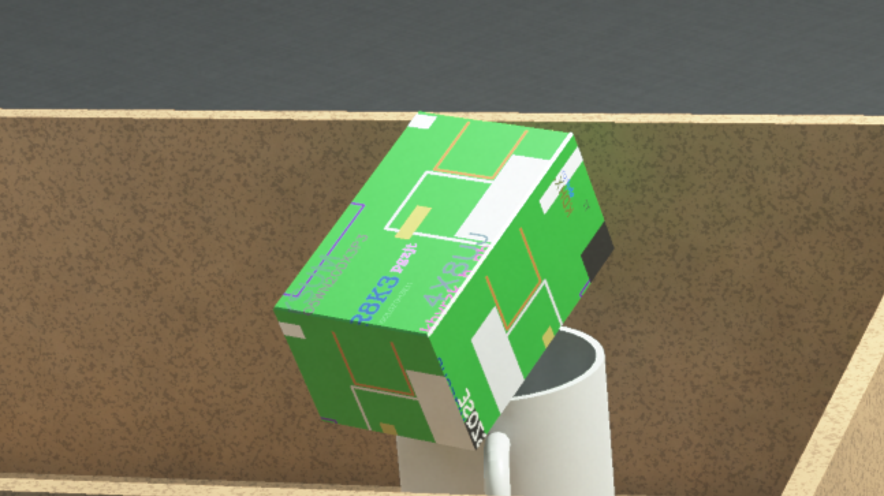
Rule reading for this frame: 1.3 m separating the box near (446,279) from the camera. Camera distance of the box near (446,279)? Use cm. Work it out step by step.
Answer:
Depth ≈ 130.0 cm (your figure)
Answer: 130.0 cm
